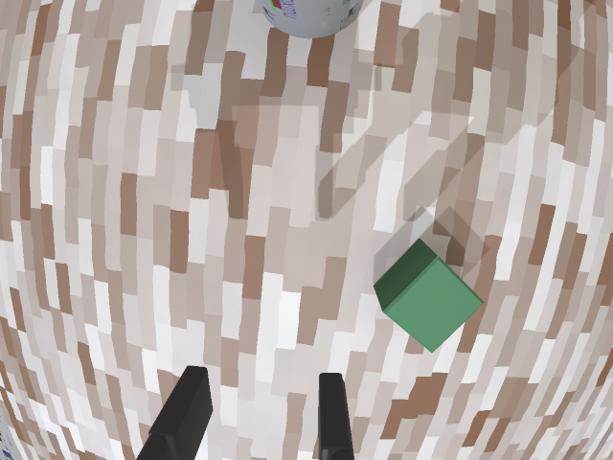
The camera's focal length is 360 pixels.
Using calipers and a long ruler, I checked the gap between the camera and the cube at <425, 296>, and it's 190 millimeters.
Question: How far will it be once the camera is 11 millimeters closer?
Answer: It works out to 179 millimeters.

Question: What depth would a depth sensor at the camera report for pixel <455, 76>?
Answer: The camera is 204 millimeters from pixel <455, 76>.

